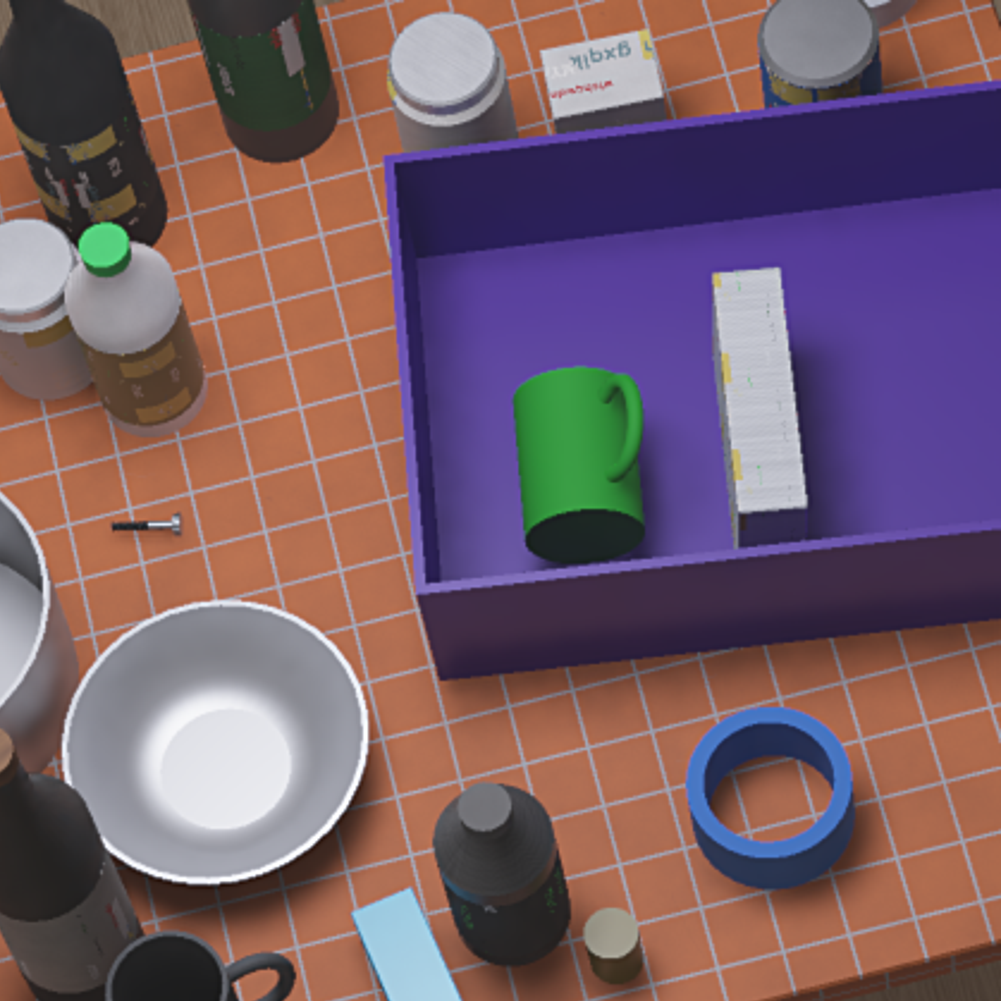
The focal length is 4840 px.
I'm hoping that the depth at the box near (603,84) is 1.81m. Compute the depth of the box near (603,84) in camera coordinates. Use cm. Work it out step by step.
Actual size ≈ 6.8 cm
Opposite edges: (550, 96), (658, 74)
Size in the image = √((658 − 550)² + (96 − 74)²) = 110 px
Distance from the camera = focal length × actual size ÷ size in the image = 4840 × 6.8 ÷ 110 = 299.2 cm
